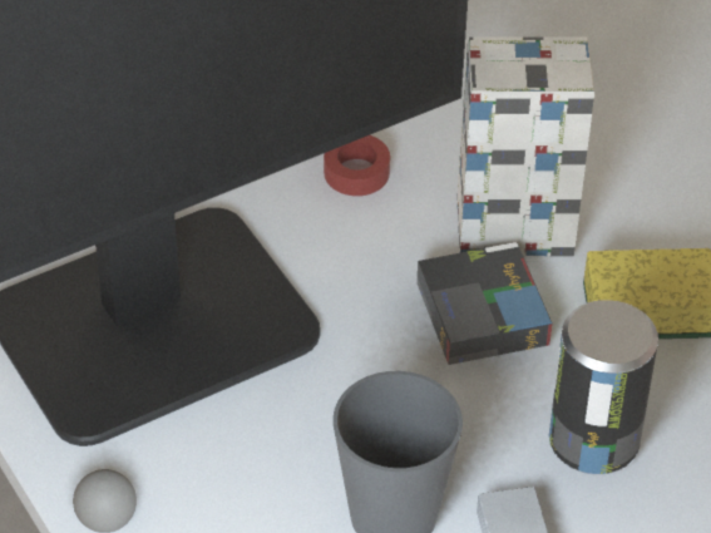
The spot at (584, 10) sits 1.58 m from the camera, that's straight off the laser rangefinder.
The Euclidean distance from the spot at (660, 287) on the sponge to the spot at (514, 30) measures 0.29 m.
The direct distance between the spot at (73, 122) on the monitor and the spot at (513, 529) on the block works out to 0.34 m.
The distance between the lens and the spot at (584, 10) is 1.58 m.
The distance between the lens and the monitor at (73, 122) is 1.21 m.
